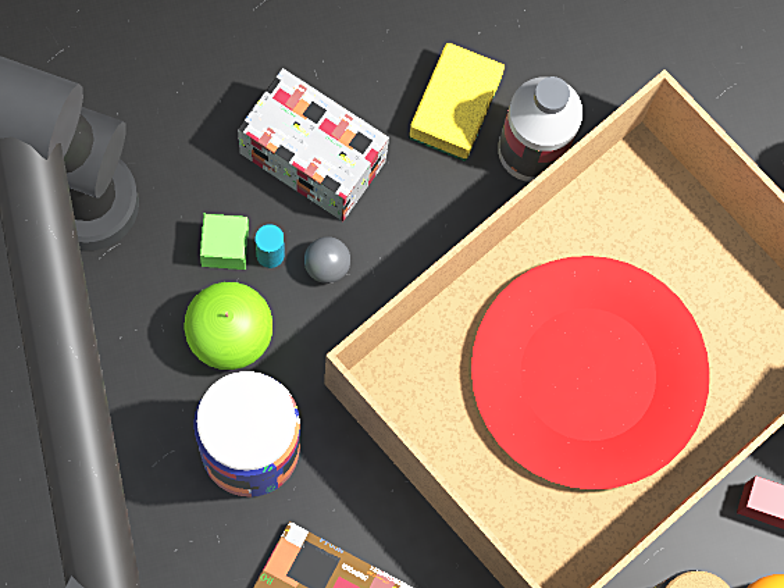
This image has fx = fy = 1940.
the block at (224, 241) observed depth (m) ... 1.76
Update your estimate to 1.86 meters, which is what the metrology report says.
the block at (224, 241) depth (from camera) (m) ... 1.86
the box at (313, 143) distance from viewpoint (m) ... 1.85
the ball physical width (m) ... 0.04
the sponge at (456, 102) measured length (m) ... 0.1
